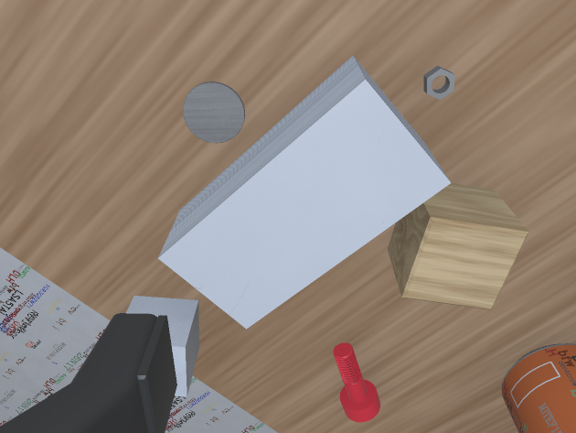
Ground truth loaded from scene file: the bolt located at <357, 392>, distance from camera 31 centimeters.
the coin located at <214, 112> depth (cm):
23.7
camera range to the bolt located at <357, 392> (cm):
31
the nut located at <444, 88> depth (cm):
22.8
